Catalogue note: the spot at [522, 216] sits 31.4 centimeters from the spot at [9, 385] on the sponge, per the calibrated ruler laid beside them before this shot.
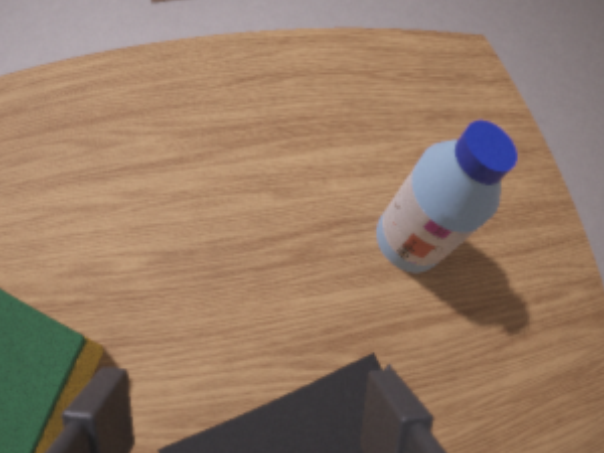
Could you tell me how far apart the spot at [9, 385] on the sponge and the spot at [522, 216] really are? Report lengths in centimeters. 31.4 centimeters
